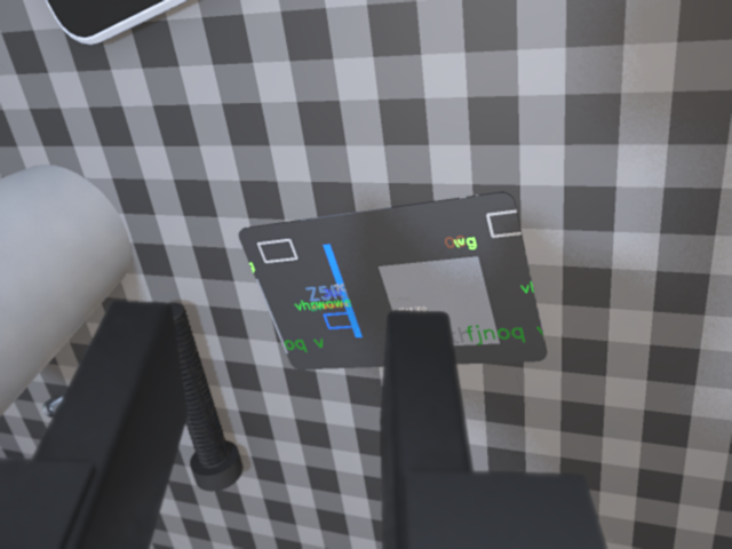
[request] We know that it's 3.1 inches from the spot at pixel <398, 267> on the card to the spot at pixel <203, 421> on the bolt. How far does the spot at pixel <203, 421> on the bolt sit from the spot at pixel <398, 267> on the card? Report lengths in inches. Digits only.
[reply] 3.1
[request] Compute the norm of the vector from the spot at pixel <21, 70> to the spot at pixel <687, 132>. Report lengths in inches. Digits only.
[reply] 5.9
